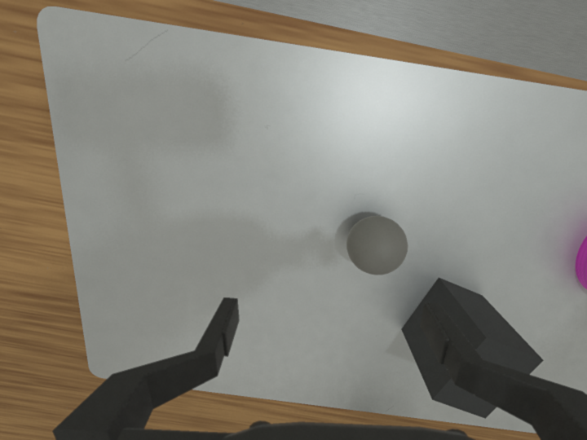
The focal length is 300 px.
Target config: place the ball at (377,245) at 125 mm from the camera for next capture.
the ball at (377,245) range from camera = 194 mm
